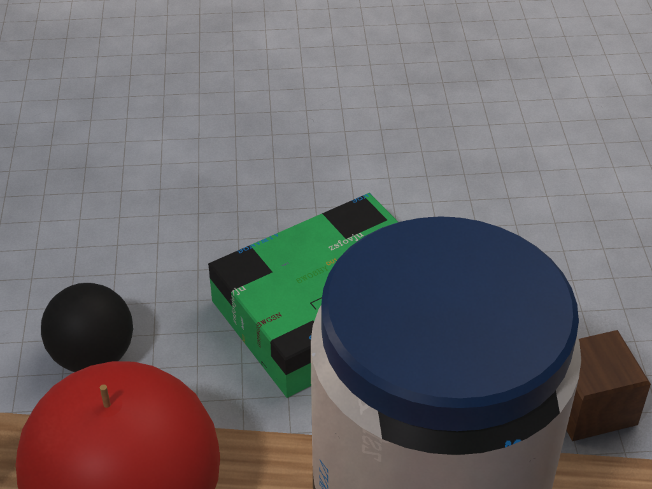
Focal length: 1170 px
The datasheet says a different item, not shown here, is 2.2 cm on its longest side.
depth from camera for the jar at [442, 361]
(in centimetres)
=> The camera is 34.2 cm from the jar at [442, 361].
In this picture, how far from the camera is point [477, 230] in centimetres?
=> It's roughly 38.1 cm from the lens.
